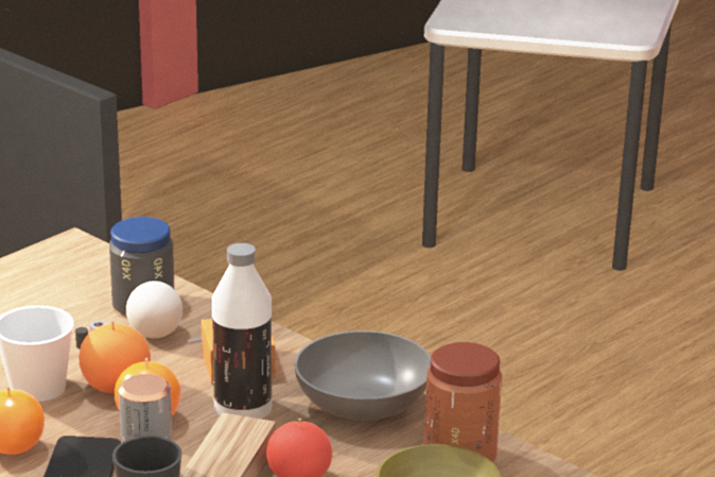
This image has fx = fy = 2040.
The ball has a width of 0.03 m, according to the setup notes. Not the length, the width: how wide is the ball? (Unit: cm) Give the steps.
Real size ≈ 3.0 cm (given)
So the width is 3.0 cm.
